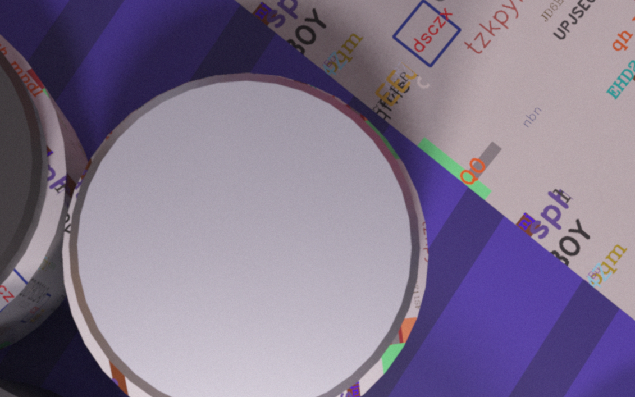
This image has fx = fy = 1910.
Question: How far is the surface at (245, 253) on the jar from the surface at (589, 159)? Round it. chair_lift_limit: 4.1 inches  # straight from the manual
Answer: 6 inches

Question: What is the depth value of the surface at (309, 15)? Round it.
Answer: 21 inches

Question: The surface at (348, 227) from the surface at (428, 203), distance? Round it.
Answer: 5 inches

